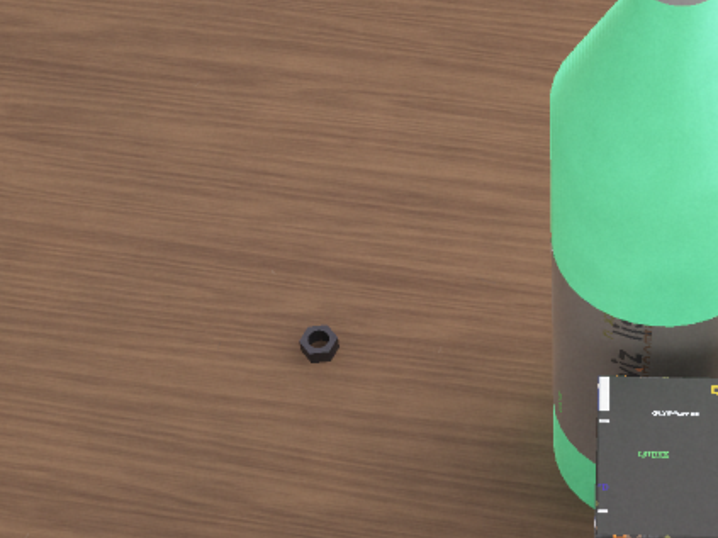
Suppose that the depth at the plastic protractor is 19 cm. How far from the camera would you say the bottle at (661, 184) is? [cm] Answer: 61.8 cm.
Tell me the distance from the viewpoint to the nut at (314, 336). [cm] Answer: 87.9 cm.
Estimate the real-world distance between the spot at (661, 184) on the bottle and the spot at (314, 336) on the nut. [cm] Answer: 29.6 cm.
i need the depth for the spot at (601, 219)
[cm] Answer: 64.5 cm.
